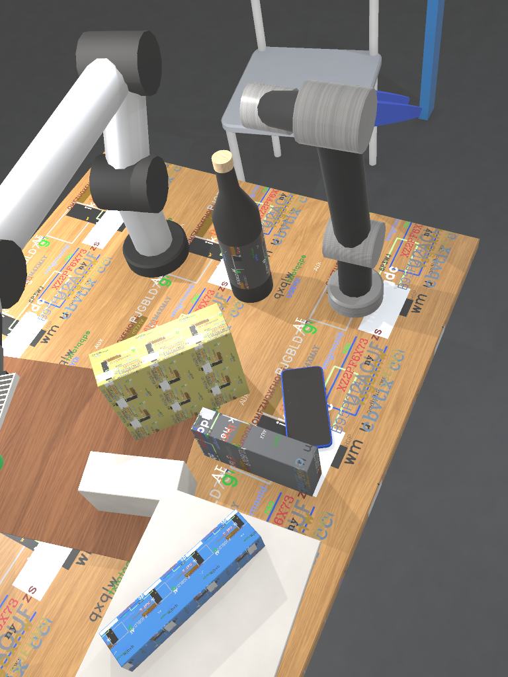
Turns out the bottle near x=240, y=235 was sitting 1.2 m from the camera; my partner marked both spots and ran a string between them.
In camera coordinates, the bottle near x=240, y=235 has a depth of 1.2 m.
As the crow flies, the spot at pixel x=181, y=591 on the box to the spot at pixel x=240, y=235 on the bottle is 0.65 m.
